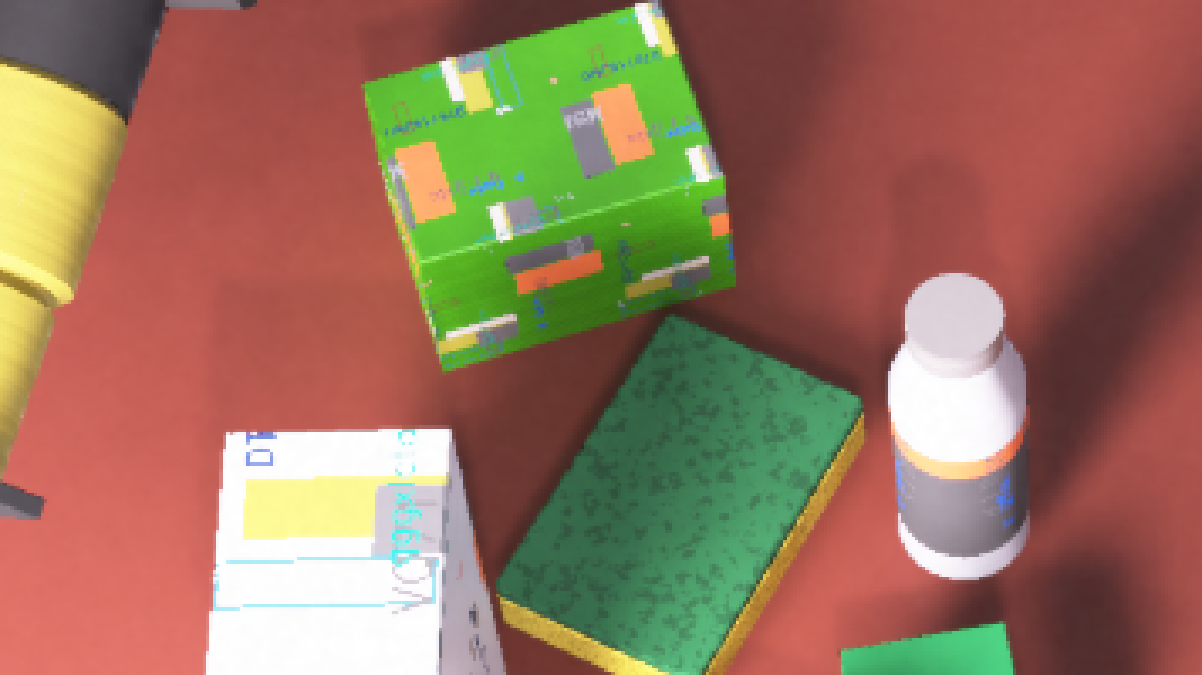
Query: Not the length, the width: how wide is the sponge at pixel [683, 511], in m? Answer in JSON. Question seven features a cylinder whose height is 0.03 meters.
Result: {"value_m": 0.08}
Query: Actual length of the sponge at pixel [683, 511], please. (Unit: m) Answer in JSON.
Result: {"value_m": 0.12}
